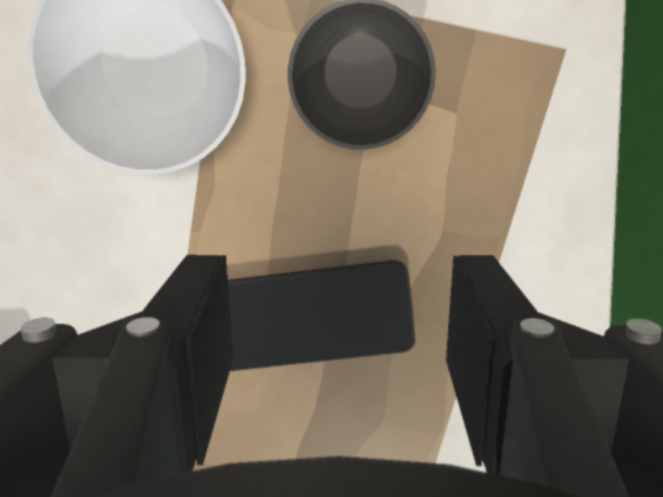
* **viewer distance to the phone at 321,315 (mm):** 481
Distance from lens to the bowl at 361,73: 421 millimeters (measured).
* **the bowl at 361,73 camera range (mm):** 421
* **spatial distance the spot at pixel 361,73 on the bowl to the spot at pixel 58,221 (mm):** 248
